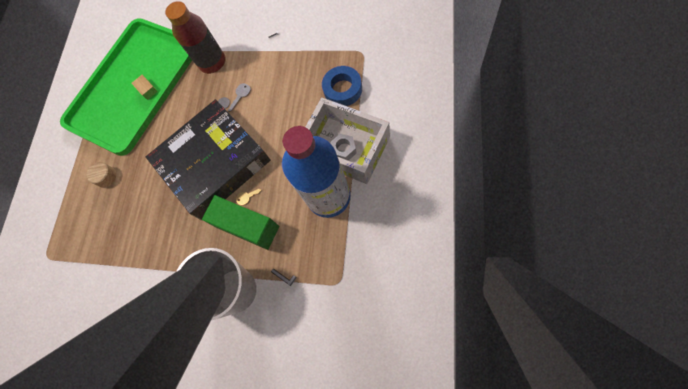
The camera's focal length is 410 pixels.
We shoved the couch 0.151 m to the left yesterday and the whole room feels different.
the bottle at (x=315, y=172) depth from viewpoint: 0.425 m
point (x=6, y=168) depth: 1.474 m
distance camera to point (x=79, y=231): 0.6 m
